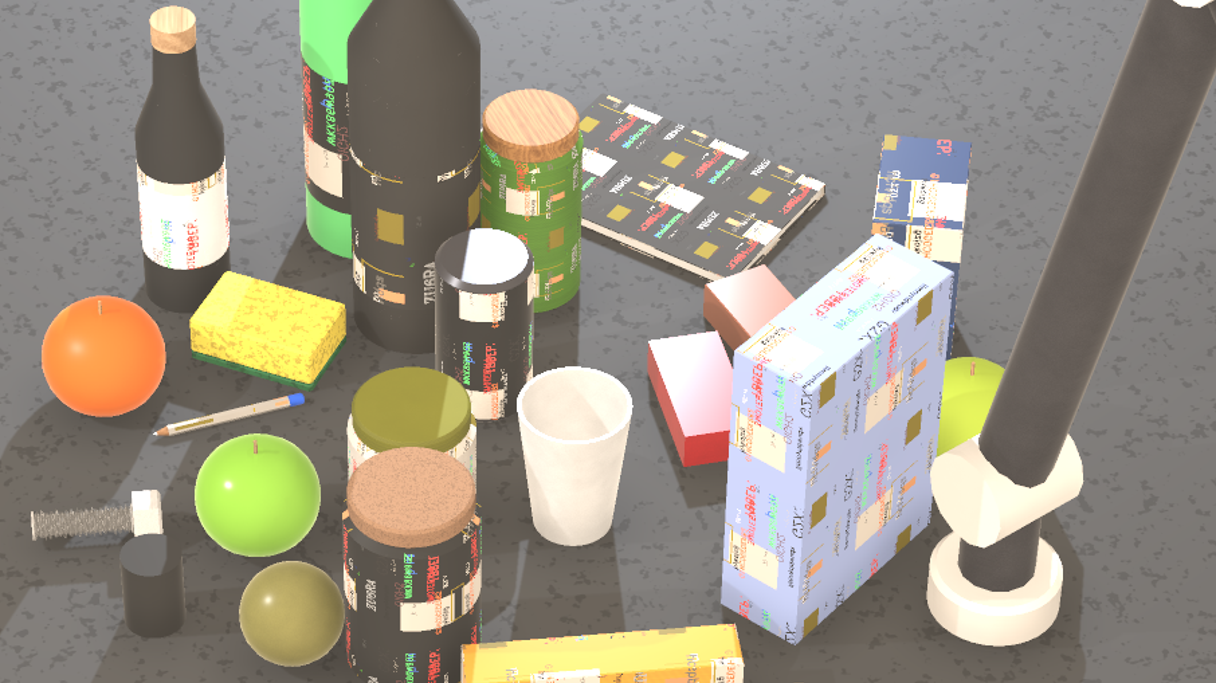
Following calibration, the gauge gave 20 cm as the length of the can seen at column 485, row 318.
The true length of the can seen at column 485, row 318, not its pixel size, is 20 cm.
